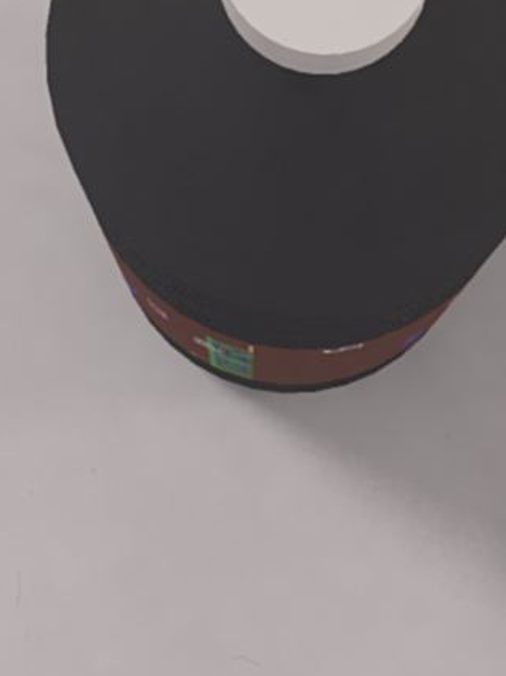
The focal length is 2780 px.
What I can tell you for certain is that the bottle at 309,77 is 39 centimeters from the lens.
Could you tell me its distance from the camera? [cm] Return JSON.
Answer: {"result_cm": 39}
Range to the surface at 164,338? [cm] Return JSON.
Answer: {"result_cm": 67.8}
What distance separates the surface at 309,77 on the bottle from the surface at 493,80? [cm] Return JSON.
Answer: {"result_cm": 4.3}
